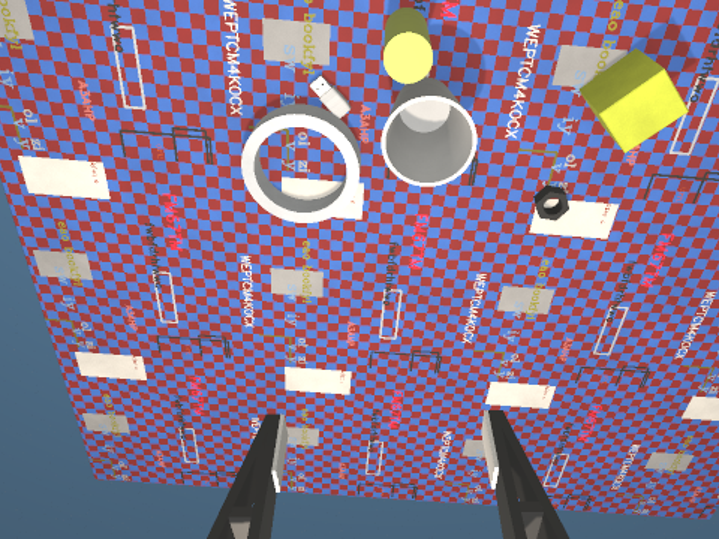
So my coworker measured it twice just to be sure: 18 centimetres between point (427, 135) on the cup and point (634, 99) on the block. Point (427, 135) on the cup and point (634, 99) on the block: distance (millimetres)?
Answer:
180 mm
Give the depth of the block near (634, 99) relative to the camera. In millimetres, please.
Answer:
around 465 mm
